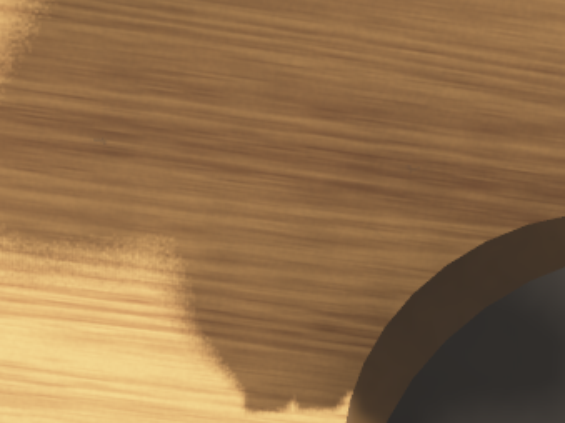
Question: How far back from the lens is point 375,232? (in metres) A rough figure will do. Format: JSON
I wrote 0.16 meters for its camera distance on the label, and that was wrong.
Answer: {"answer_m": 0.13}

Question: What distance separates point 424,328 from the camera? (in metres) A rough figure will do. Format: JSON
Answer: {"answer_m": 0.12}

